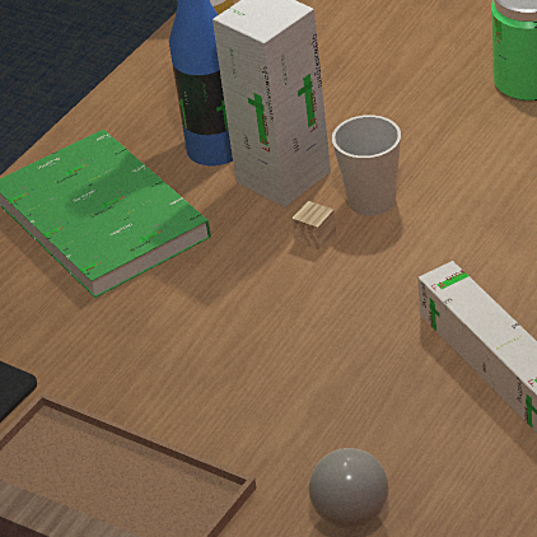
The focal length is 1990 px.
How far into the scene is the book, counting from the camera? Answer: Approx. 1.95 meters
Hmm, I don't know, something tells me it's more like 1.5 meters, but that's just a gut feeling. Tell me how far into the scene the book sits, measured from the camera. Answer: Approx. 1.95 meters
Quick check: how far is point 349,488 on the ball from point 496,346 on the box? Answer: Approx. 0.21 meters
